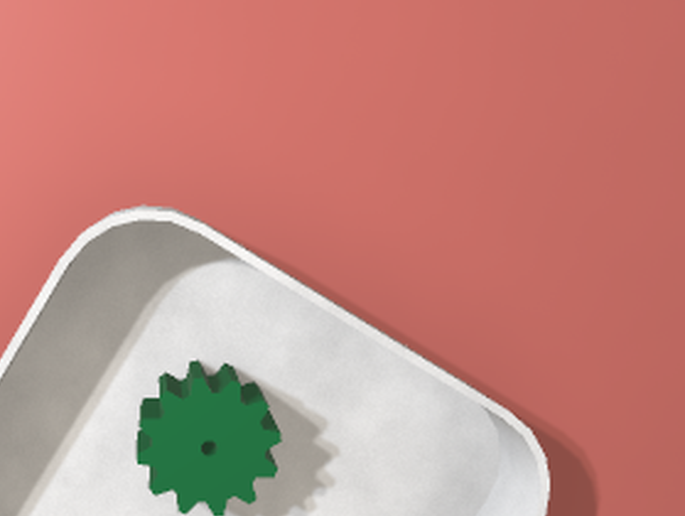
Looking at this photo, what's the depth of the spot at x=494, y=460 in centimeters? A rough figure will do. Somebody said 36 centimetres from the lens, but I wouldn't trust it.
29 centimetres

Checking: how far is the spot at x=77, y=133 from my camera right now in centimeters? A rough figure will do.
24 centimetres

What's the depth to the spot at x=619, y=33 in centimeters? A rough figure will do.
29 centimetres

